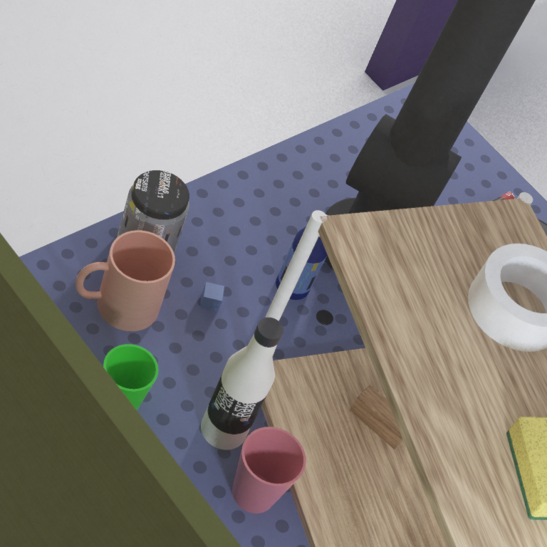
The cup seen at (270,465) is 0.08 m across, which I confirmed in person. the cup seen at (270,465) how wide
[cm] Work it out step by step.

Real span = 8.0 cm (as stated)
So the width is 8.0 cm.
